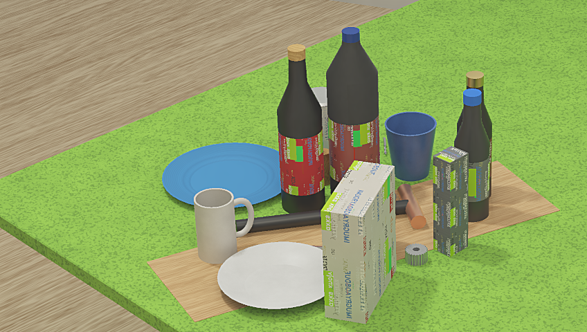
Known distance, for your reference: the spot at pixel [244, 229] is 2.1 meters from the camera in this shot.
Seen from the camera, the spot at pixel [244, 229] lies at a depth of 2.1 meters.
